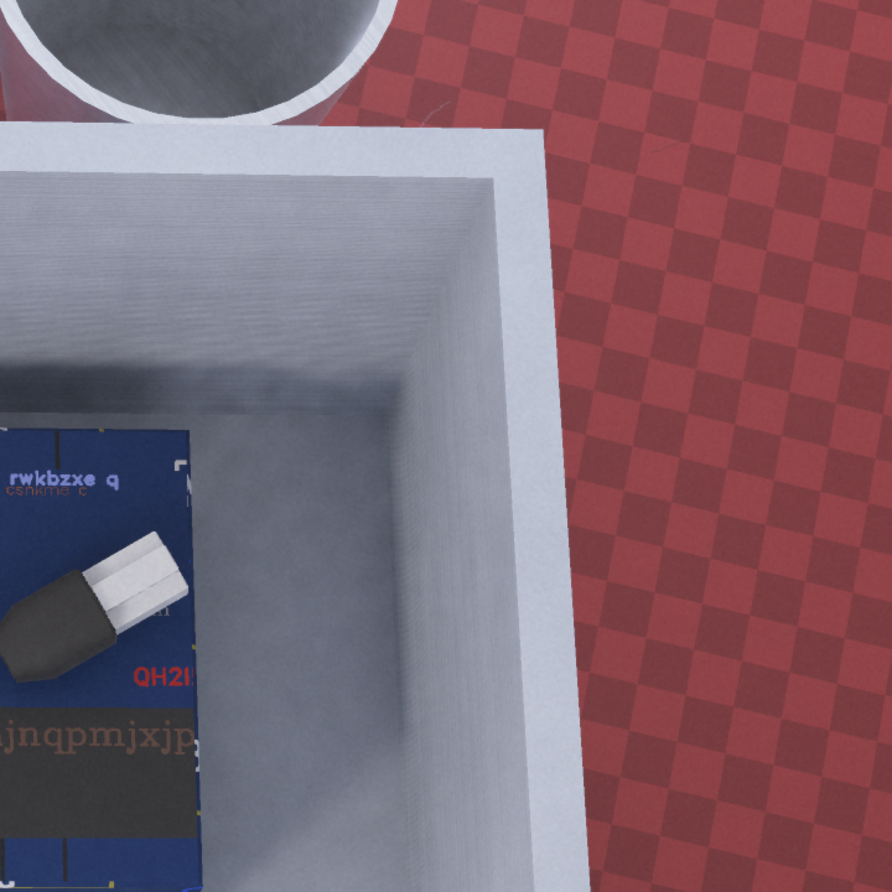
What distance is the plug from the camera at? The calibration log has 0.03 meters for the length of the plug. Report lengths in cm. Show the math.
Physical size: about 3.0 cm, as given
Opposite edges: (2, 659), (174, 560)
Size in the image = sqrt((174 - 2)^2 + (659 - 560)^2) = 198 px
Focal length: about 4380 px
Distance = focal length * physical size / size in the image = 4380 * 3.0 / 198 = 66.4 cm
